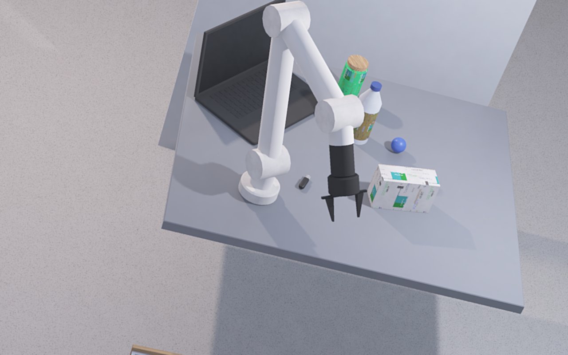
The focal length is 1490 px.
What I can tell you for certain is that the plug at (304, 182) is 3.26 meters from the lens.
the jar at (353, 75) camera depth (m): 3.48
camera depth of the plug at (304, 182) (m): 3.26
